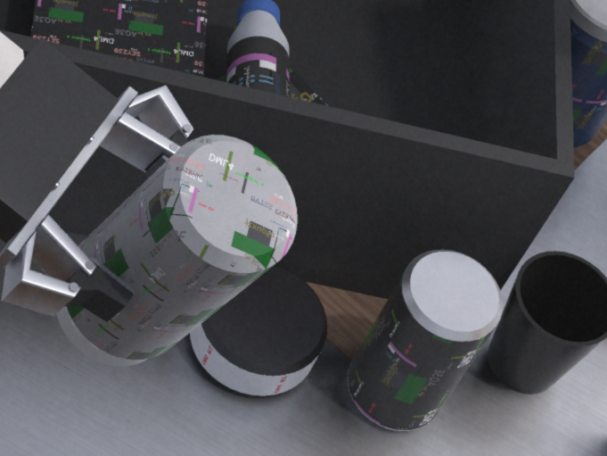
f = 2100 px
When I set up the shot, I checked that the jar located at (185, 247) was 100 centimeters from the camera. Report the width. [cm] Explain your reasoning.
Distance = 100.0 cm (given)
Edge pixels: (124, 202), (223, 305)
Size in the image = sqrt((223 - 124)**2 + (305 - 202)**2) = 143 px
Actual size = distance * size in the image / focal length = 100.0 * 143 / 2100 = 6.8 cm
